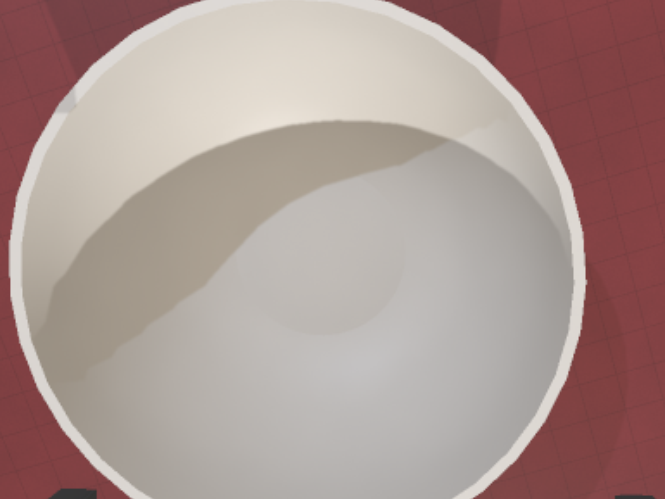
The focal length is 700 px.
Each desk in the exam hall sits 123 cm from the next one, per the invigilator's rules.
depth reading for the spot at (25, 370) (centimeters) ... 26
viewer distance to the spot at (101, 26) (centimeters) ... 24
